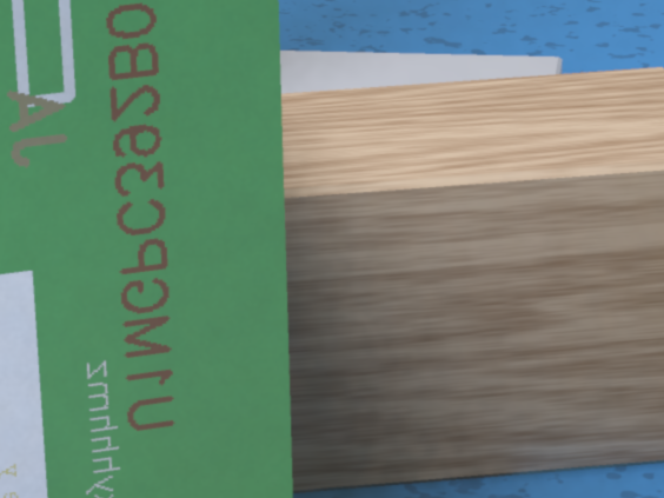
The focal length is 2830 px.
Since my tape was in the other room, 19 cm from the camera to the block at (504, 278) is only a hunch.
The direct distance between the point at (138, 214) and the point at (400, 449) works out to 17 cm.
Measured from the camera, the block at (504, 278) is 48.5 cm away.
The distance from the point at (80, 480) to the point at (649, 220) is 16.7 cm.
